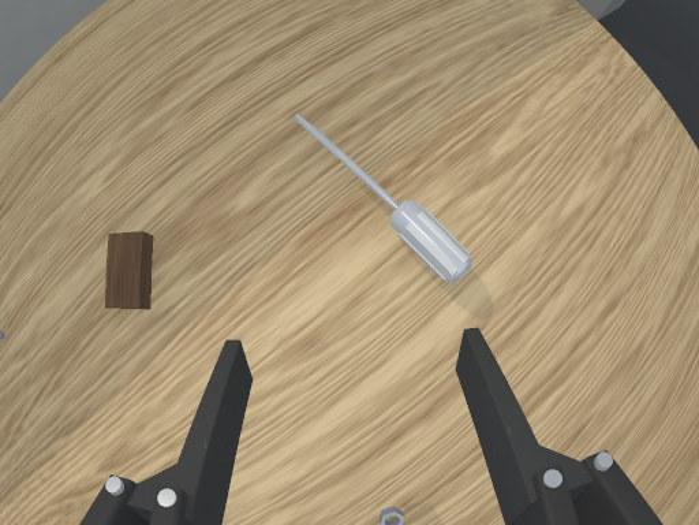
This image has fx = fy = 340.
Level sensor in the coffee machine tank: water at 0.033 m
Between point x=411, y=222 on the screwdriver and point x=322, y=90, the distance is 0.105 m.
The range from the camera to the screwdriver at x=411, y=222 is 0.169 m.
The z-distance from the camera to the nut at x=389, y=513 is 0.159 m.
